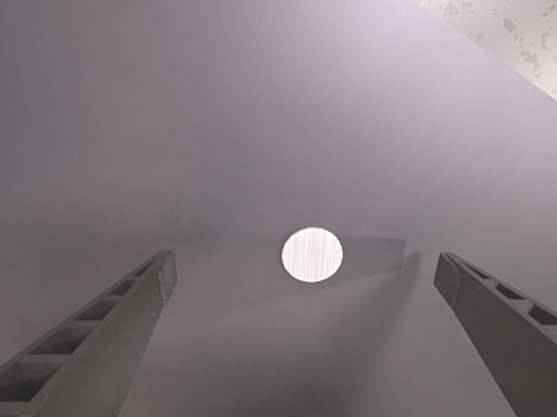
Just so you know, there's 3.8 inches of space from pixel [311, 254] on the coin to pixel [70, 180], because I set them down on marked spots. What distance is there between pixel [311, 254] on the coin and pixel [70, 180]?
3.8 inches
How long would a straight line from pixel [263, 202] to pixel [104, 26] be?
3.1 inches
